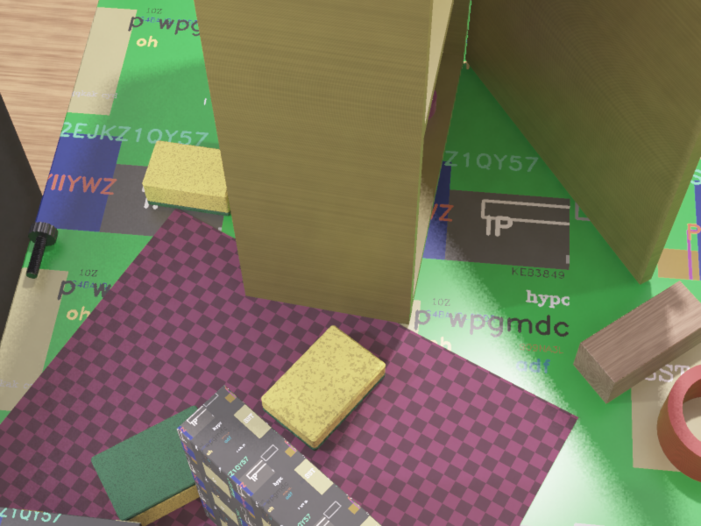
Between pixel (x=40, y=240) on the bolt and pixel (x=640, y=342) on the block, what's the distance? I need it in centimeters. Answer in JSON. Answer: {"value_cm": 60.3}
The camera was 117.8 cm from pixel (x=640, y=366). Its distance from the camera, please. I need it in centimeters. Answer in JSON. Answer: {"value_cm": 117.8}
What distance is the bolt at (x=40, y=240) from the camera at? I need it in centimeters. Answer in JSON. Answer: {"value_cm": 129.7}
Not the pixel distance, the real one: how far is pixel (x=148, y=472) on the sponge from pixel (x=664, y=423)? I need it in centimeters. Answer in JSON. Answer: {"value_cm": 50.5}
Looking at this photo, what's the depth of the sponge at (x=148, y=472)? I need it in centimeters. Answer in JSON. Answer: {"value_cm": 113.4}
